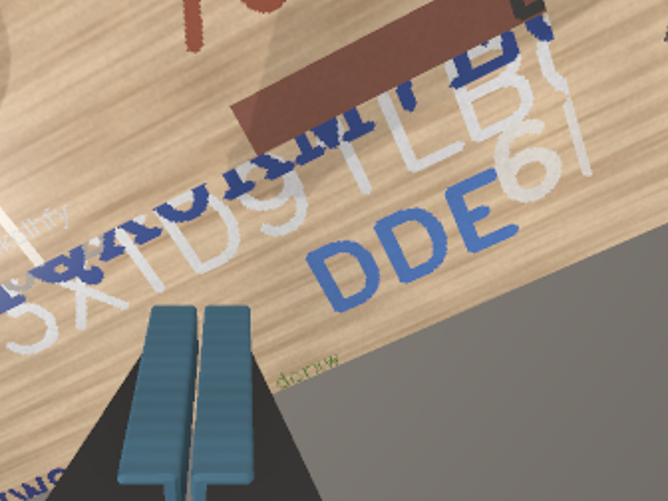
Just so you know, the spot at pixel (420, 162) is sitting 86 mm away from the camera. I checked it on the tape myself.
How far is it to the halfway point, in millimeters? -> 43 mm
